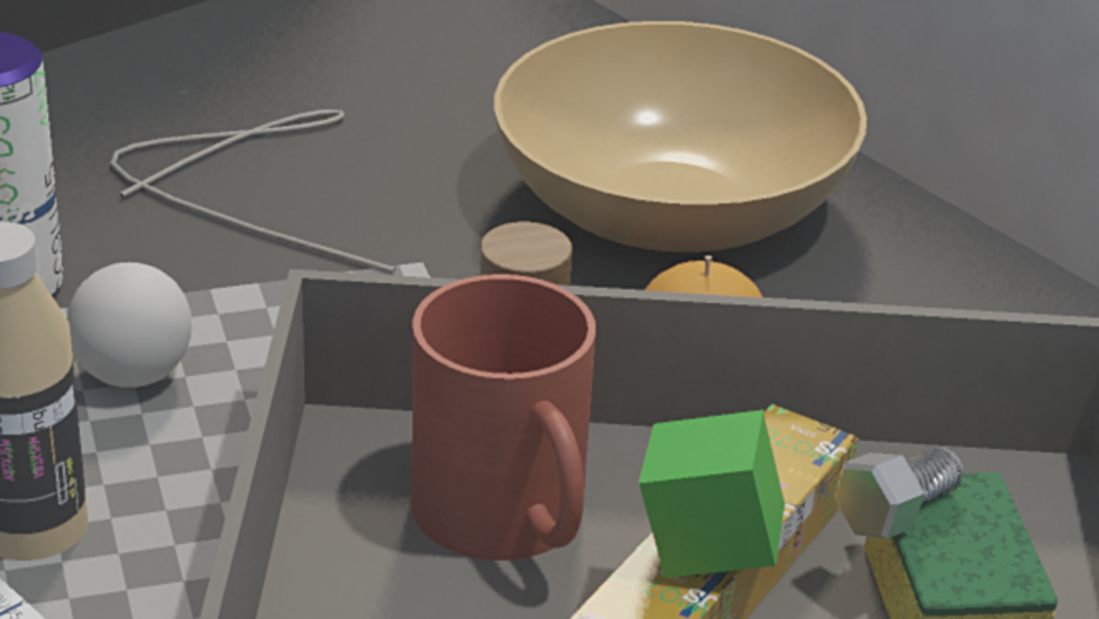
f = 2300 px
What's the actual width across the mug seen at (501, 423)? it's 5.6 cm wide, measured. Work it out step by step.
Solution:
Physical size = 5.6 cm (given)
So the width is 5.6 cm.
